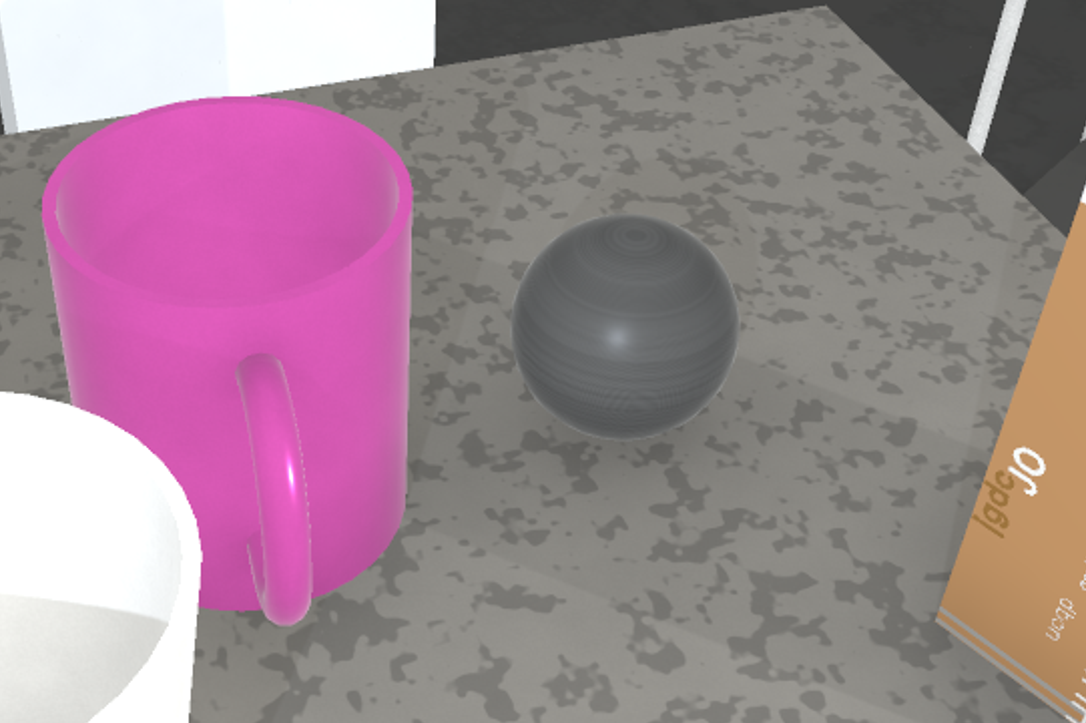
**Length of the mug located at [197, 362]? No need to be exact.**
approximately 12 cm

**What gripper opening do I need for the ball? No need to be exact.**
approximately 6 cm

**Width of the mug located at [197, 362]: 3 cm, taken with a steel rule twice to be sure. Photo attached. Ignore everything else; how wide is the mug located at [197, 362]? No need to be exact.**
3 cm

